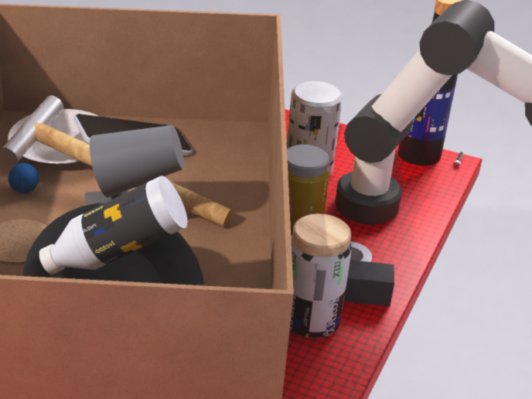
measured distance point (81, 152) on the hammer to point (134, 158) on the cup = 0.152 meters
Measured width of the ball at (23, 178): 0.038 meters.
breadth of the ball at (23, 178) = 0.038 meters
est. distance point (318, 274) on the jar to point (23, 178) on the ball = 0.444 meters
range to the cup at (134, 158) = 1.213 meters
